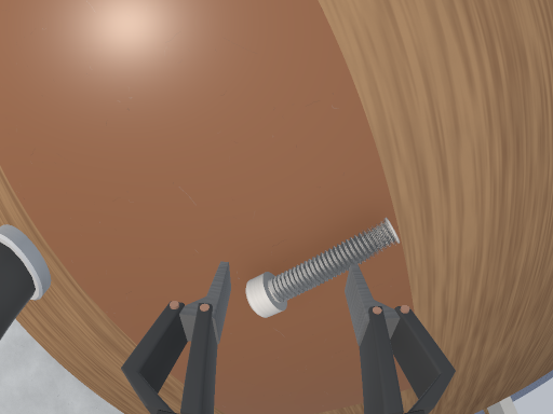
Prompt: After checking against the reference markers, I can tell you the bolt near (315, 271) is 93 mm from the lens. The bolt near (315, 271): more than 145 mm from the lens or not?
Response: nope

